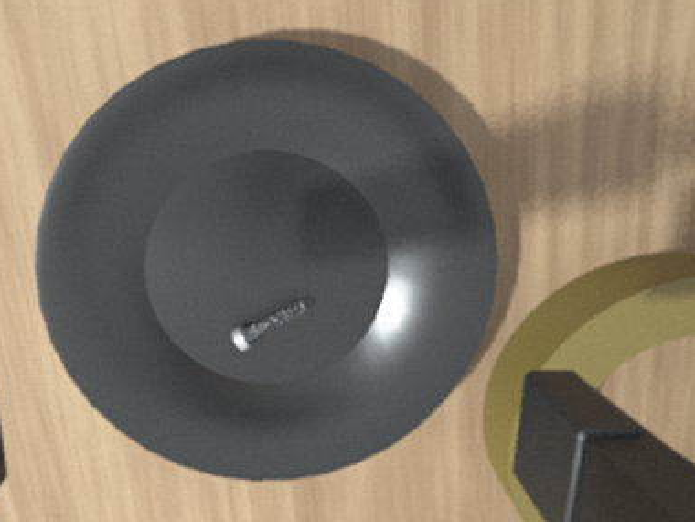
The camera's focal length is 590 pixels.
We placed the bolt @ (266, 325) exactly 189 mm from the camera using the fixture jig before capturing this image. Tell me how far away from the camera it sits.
189 mm
